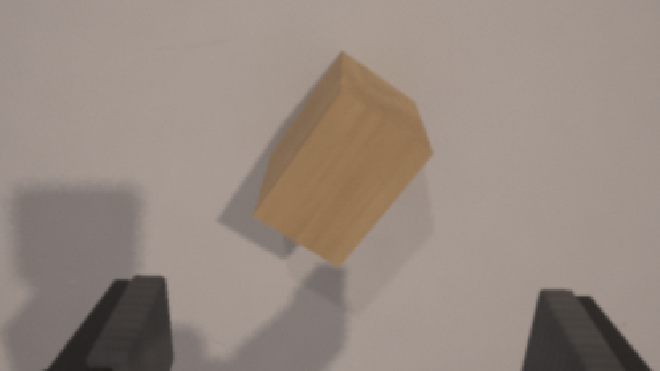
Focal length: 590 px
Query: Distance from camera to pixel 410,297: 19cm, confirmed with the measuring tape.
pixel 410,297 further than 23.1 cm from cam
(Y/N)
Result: N
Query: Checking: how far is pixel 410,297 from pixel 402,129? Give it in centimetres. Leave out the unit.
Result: 7.9
